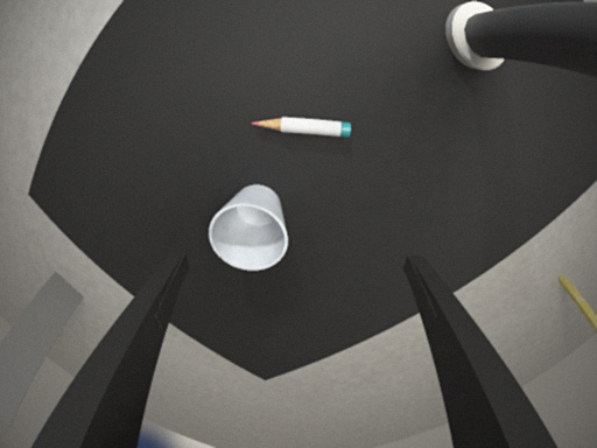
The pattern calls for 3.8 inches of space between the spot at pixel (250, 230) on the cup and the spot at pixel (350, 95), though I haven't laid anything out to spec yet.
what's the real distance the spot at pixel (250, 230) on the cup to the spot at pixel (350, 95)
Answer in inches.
Approx. 8.8 inches

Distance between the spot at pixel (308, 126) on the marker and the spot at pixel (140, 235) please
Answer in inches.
Approx. 12.7 inches

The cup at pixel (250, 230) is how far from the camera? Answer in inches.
Approx. 15.1 inches

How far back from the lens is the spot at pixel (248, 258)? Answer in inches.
Approx. 13.6 inches

